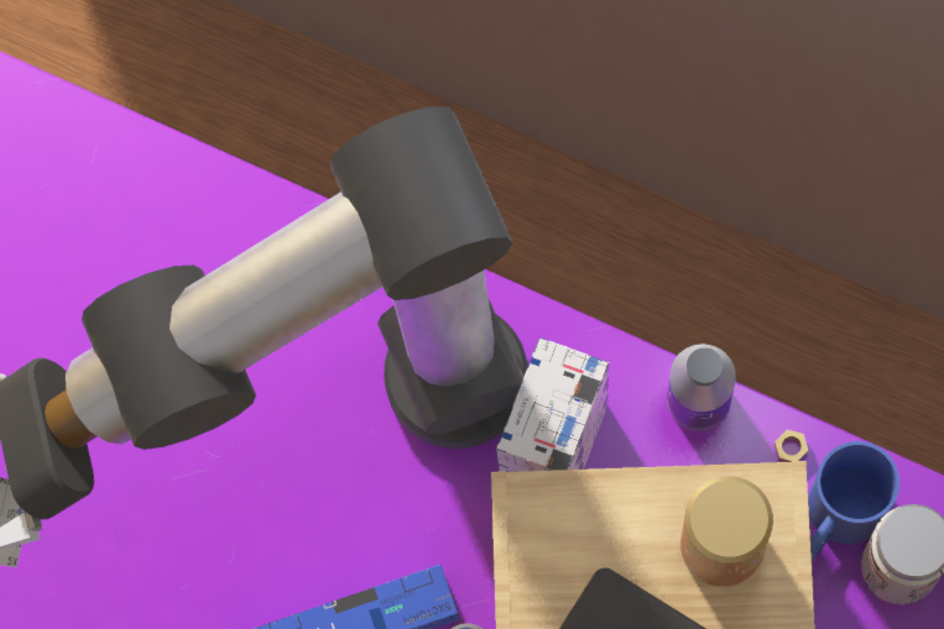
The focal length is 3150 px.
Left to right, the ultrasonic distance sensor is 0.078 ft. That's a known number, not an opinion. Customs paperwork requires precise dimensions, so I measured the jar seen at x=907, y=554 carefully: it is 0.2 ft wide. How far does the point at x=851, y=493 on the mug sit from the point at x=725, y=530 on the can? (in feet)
1.2
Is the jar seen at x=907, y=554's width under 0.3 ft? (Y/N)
Y.
